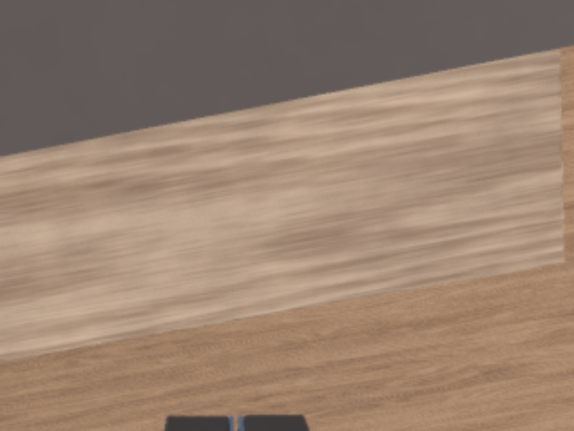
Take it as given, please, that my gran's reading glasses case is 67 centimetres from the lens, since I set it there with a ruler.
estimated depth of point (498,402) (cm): 131
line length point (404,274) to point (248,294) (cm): 8.2
